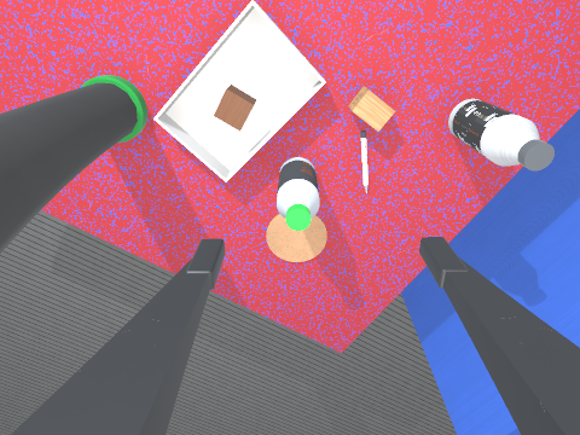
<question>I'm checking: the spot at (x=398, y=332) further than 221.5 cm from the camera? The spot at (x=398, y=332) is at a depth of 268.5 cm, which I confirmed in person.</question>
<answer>Yes</answer>
